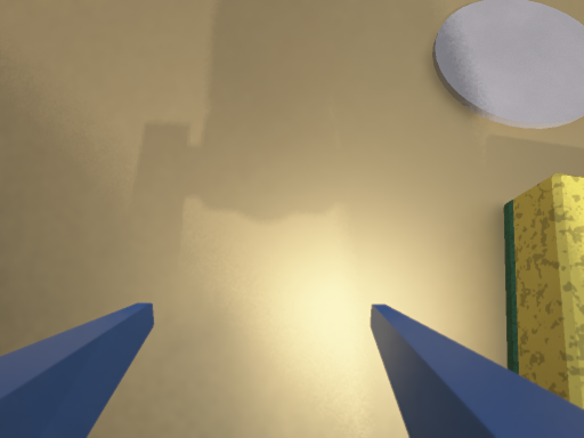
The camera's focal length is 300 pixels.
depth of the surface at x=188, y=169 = 0.16 m
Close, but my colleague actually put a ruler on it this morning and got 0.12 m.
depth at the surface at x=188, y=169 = 0.12 m
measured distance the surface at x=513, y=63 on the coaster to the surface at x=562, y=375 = 0.12 m
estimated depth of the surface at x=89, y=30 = 0.15 m
